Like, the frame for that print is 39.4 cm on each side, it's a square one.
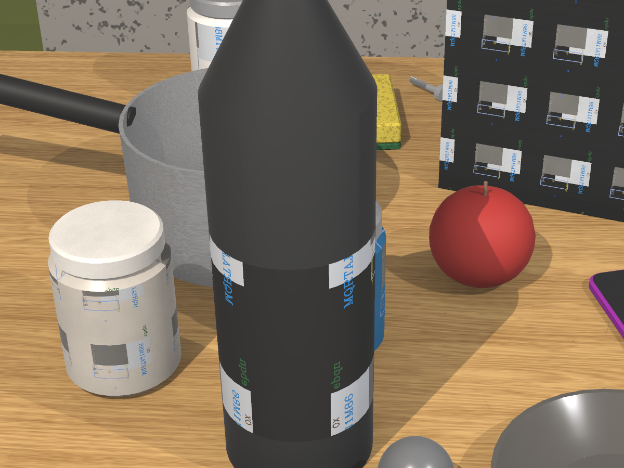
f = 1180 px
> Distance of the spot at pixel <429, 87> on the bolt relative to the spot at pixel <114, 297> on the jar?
47.8 cm
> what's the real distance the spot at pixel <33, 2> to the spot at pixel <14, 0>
5.4 cm
